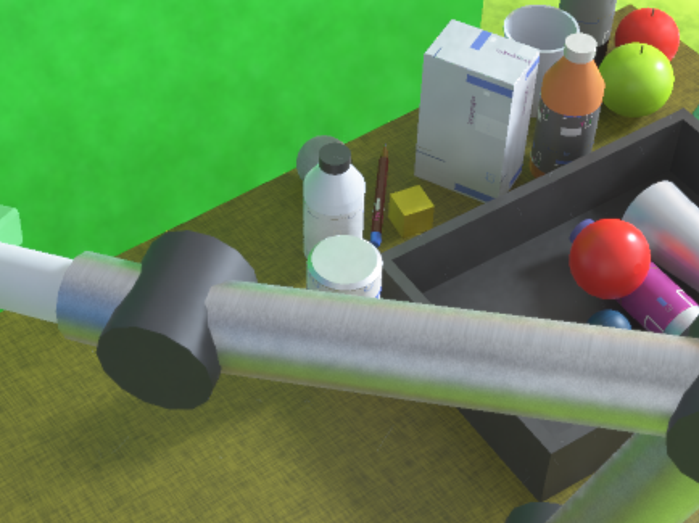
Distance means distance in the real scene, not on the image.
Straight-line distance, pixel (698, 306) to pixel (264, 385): 0.404 m.
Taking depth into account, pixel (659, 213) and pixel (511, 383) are 0.638 m apart.
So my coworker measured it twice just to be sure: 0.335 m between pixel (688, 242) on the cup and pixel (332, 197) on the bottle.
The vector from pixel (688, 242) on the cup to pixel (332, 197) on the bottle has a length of 0.335 m.
